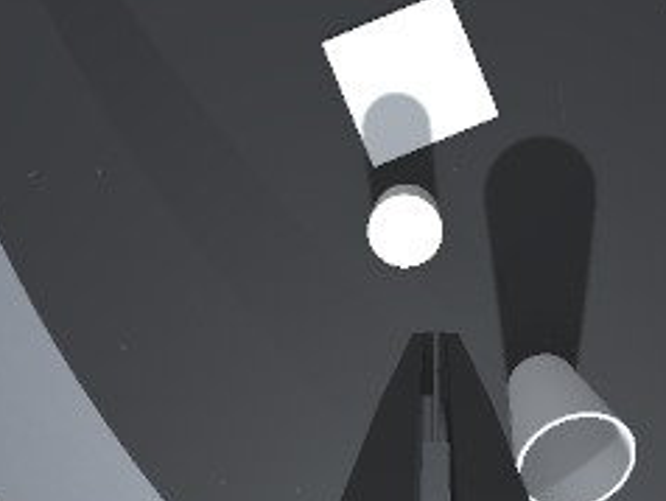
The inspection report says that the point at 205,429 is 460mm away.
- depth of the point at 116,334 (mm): 451
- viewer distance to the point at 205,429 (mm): 460
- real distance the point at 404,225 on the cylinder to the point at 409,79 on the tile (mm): 100
